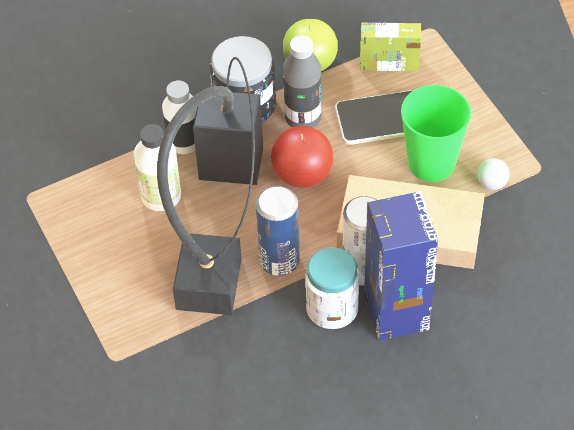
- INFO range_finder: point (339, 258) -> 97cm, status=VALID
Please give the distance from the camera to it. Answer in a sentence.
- It's 97cm, as stated.
